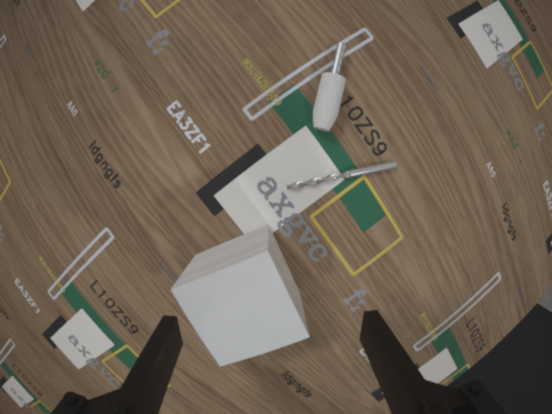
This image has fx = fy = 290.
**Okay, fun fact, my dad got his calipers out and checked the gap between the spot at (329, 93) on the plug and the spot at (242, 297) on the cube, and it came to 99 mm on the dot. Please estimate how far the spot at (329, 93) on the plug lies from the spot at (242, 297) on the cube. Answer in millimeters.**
99

